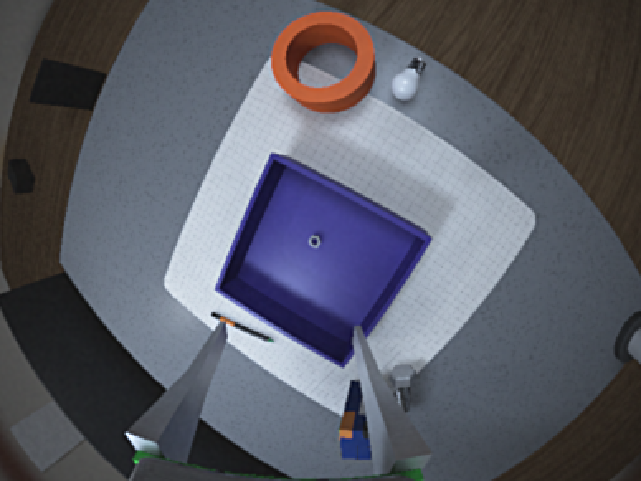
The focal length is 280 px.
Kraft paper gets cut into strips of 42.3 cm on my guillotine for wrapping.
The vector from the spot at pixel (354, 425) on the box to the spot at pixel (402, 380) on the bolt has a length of 8.2 cm.
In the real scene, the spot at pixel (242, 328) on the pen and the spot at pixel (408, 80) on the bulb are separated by 37.5 cm, point to point.
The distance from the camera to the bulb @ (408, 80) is 24.4 cm.
